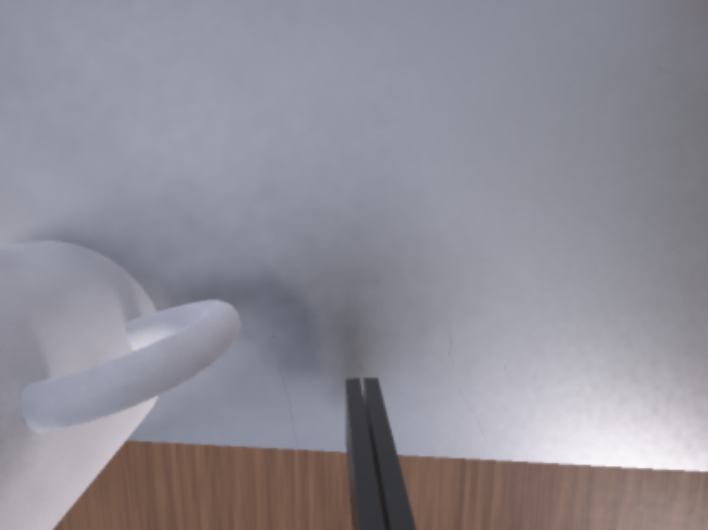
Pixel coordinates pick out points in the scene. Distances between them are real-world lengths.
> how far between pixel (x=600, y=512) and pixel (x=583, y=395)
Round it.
5 centimeters.
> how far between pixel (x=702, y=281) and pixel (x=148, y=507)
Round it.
21 centimeters.
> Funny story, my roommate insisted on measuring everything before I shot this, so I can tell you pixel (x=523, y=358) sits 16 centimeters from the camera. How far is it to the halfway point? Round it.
8 centimeters.
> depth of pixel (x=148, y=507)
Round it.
16 centimeters.
